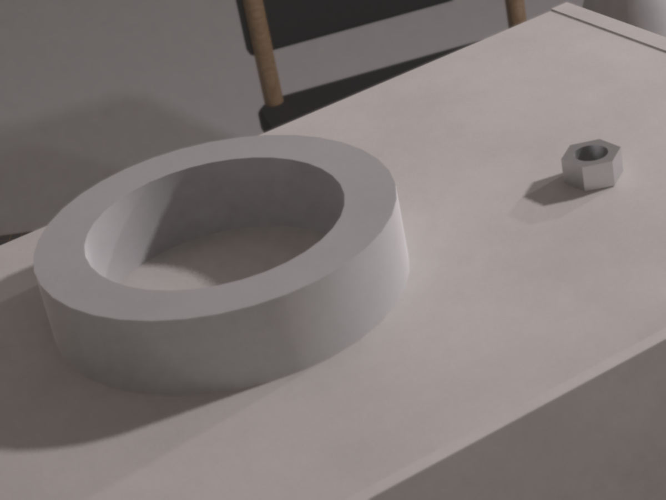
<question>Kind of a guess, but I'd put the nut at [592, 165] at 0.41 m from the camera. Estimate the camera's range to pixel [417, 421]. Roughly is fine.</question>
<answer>Around 0.43 m</answer>
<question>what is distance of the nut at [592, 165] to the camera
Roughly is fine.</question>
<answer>Around 0.51 m</answer>
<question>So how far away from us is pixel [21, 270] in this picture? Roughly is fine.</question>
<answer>Around 0.54 m</answer>
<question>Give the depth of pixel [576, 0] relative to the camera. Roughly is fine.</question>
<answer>Around 3.8 m</answer>
